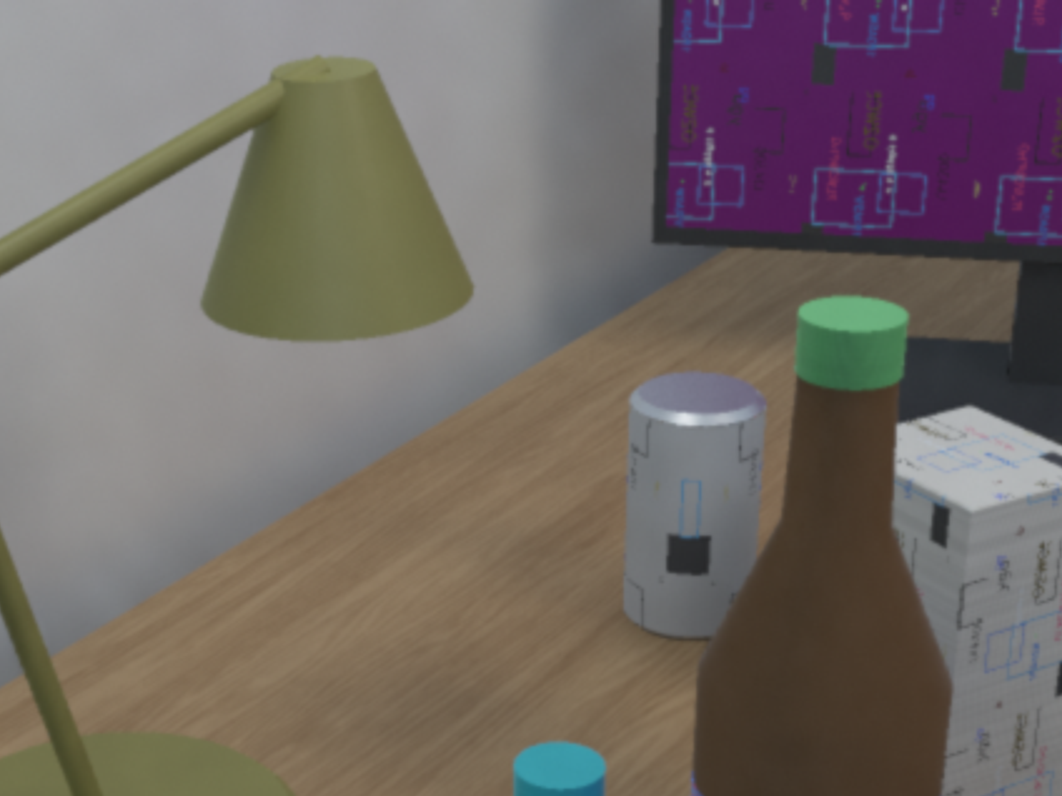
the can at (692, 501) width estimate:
63mm.
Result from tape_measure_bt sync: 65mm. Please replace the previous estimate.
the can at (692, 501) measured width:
65mm.
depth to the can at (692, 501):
1052mm.
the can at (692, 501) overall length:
135mm.
